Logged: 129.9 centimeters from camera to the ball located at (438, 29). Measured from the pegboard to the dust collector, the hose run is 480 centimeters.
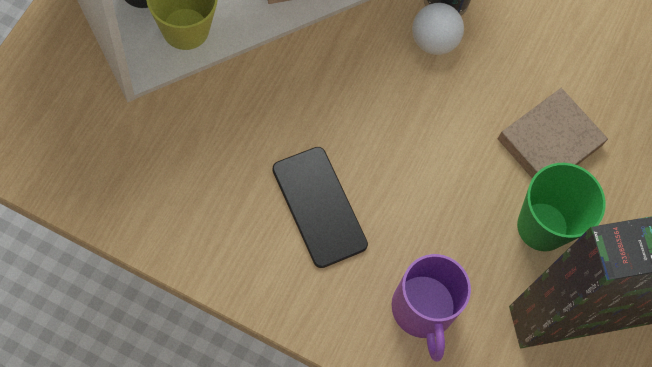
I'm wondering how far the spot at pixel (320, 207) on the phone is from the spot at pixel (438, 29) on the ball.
around 27.2 centimeters
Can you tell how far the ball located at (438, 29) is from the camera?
129.9 centimeters
